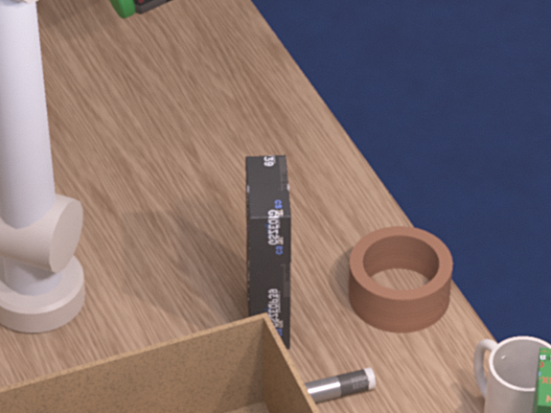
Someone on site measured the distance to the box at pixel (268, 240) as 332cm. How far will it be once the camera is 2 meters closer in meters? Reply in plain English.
That comes to 1.32 meters.
